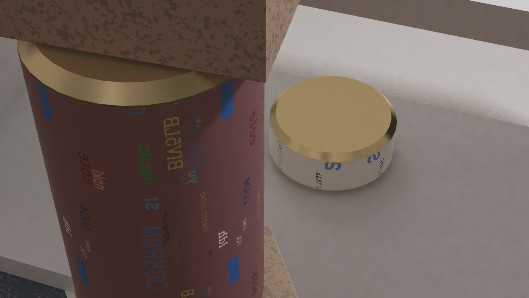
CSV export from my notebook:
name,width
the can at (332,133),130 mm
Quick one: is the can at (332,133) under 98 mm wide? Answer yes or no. No.
